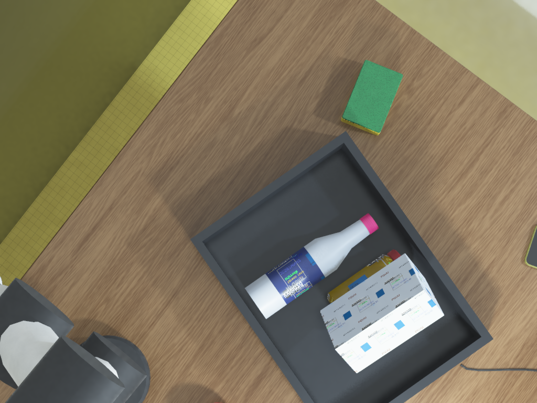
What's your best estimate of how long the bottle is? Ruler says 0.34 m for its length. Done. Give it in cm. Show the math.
True size = 34.0 cm (given)
No estimate is needed, so the answer is 34.0 cm.
